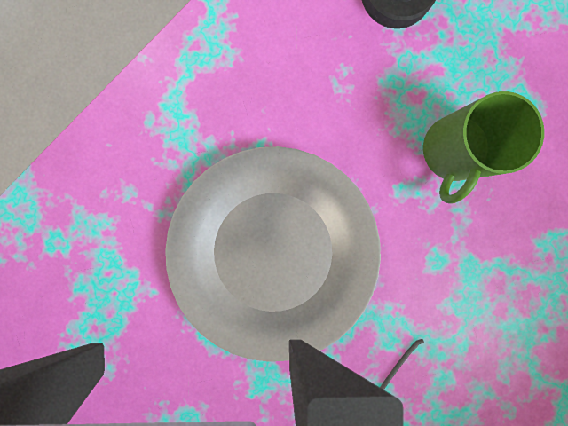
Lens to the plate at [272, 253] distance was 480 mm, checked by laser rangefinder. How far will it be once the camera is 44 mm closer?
That comes to 436 mm.
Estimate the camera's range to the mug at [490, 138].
495 mm from the camera.
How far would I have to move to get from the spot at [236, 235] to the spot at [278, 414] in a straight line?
287 mm
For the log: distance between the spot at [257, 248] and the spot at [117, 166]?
It comes to 250 mm.
